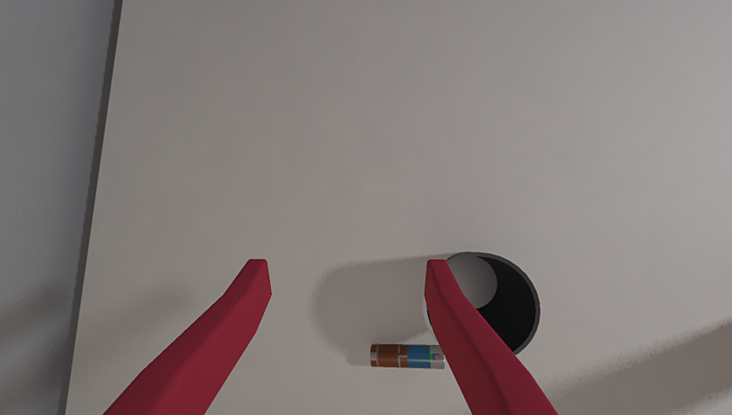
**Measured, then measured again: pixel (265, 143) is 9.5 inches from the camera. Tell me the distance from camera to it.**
9.5 inches, going by the figure you gave.

